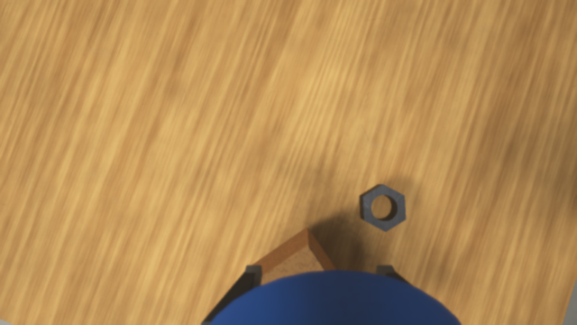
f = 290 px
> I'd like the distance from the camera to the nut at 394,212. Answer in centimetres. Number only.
23.2
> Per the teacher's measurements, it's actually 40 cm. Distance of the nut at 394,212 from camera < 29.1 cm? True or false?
false
